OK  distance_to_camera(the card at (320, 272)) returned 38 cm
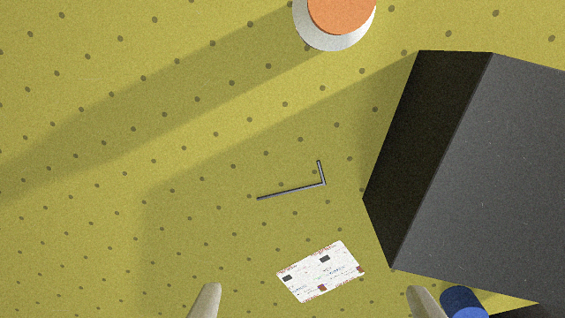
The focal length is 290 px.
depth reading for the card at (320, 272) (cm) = 38
